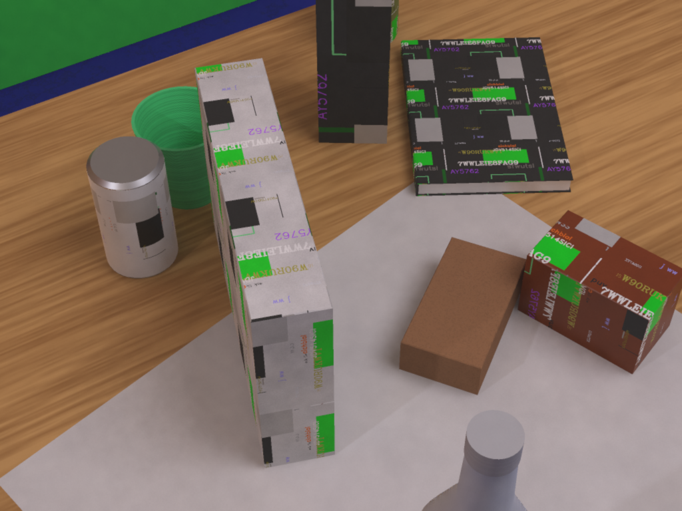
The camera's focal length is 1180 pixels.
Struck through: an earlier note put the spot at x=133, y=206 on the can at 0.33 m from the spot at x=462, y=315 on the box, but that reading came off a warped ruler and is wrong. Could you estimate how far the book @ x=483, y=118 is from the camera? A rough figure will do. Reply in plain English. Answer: Roughly 1.19 m.
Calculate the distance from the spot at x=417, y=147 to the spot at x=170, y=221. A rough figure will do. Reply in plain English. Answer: Close to 0.27 m.
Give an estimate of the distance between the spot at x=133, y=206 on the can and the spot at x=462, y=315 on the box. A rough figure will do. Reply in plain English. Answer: Approximately 0.29 m.
